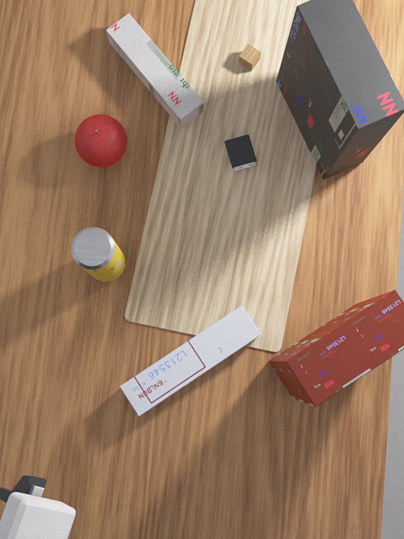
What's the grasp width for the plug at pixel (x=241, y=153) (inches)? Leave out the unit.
1.5
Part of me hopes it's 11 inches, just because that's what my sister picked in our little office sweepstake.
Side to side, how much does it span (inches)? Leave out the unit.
1.5
